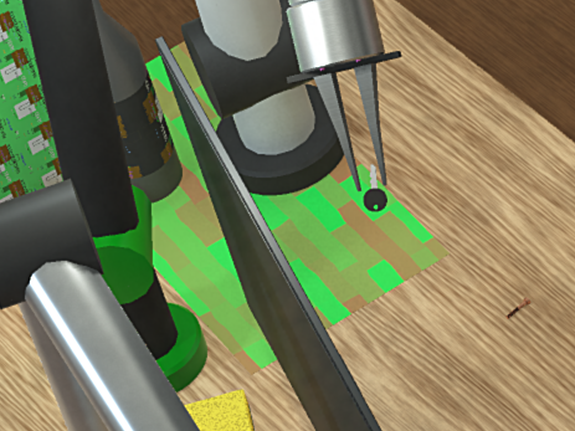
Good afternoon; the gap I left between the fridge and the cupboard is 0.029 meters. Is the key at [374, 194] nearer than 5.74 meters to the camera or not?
yes

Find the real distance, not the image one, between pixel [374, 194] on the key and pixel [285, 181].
Somewhere around 0.56 meters.

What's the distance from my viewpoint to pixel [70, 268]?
4.21 meters from the camera.

